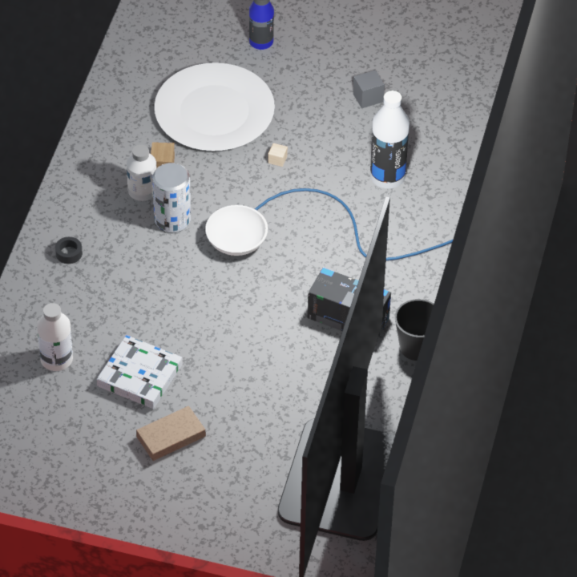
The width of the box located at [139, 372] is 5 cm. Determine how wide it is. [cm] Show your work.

Physical span = 5.0 cm, as given
So the width is 5.0 cm.
